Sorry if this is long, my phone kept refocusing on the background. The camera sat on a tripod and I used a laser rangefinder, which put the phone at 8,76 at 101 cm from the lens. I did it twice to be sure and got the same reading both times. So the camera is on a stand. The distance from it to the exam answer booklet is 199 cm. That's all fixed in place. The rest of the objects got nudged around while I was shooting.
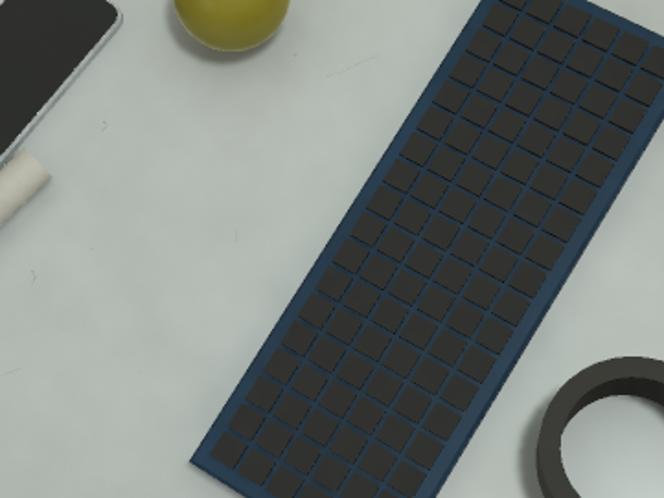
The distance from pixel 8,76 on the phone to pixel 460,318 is 39 cm.
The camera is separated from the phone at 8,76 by 101 cm.
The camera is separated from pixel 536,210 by 92 cm.
